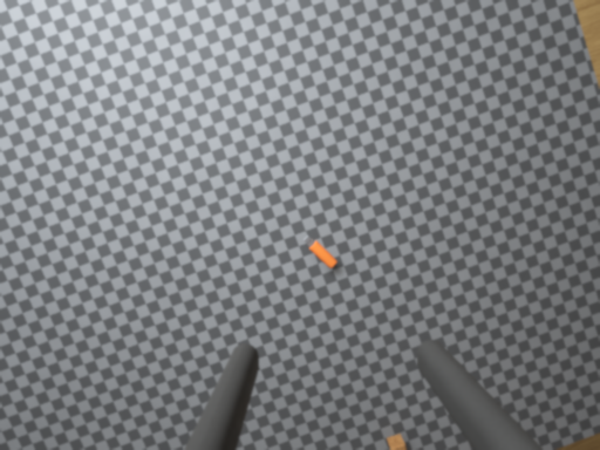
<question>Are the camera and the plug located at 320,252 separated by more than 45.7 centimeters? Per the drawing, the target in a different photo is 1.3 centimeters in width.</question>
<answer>no</answer>
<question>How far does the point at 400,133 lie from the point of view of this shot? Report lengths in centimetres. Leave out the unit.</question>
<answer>36.5</answer>
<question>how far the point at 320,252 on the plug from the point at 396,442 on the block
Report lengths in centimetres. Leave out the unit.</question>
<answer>26.2</answer>
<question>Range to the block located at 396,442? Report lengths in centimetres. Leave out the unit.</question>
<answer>37.9</answer>
